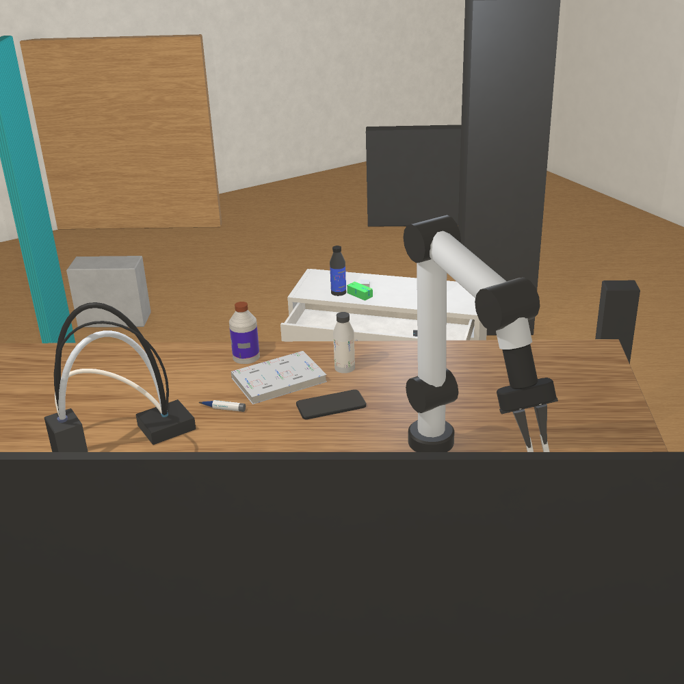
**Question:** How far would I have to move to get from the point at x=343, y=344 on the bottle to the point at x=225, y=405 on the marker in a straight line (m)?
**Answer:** 0.31 metres

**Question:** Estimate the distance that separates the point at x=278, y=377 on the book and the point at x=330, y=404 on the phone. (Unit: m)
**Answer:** 0.16 metres

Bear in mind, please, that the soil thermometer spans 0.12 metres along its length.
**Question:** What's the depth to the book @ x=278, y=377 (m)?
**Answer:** 2.1 metres

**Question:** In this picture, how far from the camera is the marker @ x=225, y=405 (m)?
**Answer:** 2.01 metres

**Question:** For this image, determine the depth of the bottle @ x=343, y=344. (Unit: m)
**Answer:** 2.1 metres

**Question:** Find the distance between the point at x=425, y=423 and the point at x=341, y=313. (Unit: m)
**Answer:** 0.38 metres

